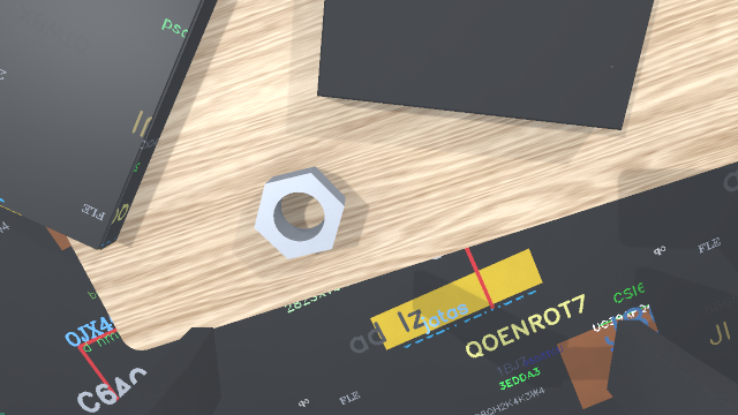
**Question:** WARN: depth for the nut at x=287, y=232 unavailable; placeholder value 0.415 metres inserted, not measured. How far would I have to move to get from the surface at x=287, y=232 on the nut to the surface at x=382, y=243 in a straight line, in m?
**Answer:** 0.051

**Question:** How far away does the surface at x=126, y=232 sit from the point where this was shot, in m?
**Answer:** 0.222

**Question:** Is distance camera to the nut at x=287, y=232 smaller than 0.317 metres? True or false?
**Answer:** True.

